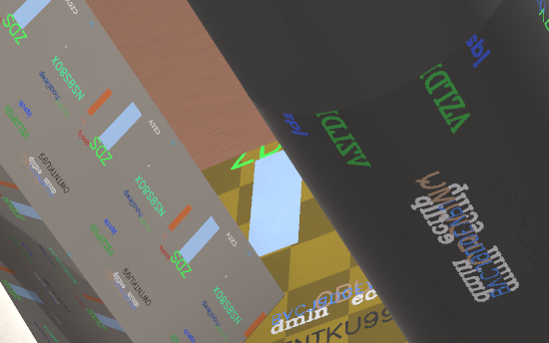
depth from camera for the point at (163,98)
2721 millimeters

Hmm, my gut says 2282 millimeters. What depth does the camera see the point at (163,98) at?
2721 millimeters

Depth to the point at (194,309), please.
804 millimeters

